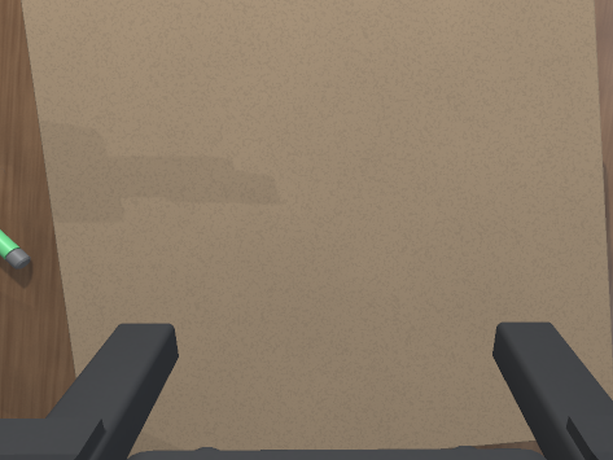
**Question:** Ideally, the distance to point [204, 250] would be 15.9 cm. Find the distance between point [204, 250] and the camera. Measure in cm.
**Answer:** approx. 20.3 cm

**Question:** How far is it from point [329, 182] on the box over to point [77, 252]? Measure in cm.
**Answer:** approx. 11.1 cm

